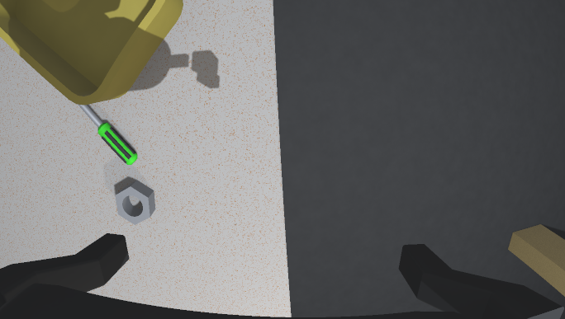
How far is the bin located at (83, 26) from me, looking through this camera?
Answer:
9.9 inches
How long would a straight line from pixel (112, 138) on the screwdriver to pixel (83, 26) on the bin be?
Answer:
5 inches
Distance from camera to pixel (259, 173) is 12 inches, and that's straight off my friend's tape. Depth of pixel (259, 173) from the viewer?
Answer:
12 inches
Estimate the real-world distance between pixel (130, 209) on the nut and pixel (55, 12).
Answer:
9.2 inches
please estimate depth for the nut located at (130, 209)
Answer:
11.6 inches
